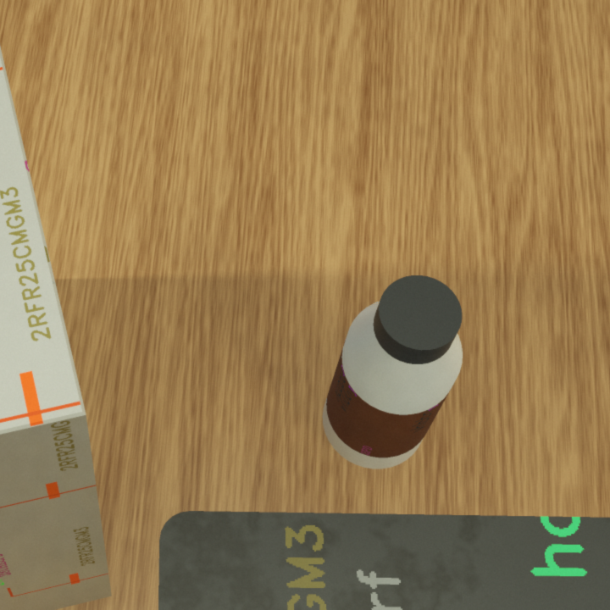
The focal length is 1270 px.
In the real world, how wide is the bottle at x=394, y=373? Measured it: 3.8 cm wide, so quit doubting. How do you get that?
Physical size = 3.8 cm, as given
So the width is 3.8 cm.
